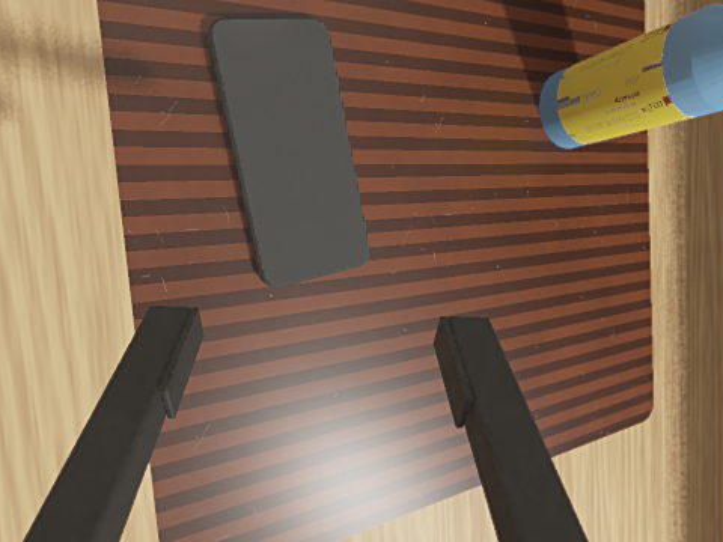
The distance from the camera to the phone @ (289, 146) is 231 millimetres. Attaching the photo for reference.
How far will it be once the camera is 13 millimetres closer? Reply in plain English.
Going by the figure you gave, it's 218 millimetres.
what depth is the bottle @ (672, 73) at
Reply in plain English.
The bottle @ (672, 73) is at a depth of 257 millimetres.
